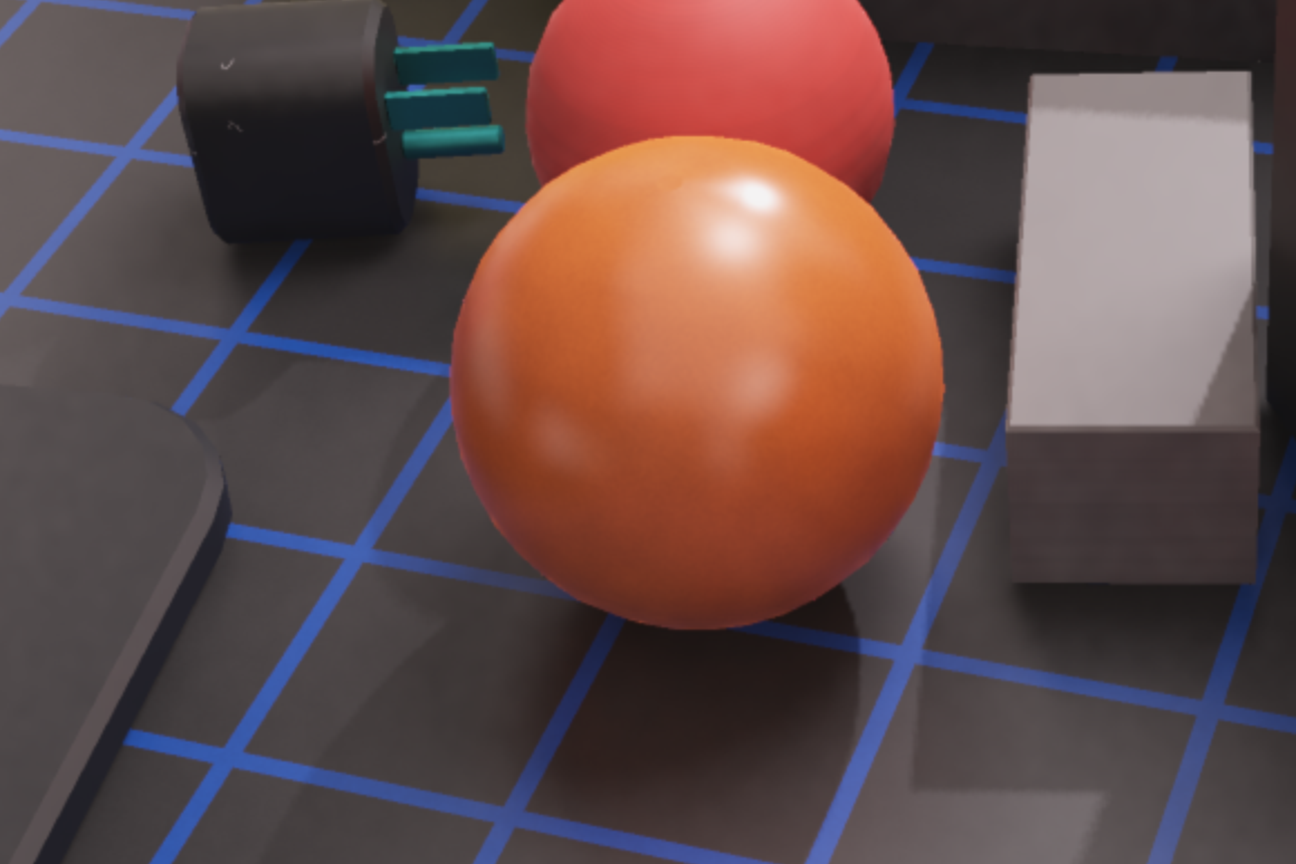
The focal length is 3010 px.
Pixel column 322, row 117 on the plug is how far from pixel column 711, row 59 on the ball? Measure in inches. About 2.9in apart.
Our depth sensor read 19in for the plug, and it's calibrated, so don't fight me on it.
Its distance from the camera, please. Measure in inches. It's 19in away.
